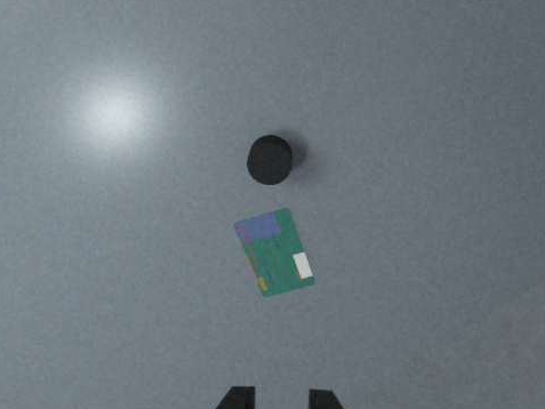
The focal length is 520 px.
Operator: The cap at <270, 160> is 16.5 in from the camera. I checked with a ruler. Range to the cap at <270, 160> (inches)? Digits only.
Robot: 16.5
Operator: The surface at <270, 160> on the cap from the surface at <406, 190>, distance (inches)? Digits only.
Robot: 4.9
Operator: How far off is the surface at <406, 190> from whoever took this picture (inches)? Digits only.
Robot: 17.6
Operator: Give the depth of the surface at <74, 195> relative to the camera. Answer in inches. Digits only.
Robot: 18.4
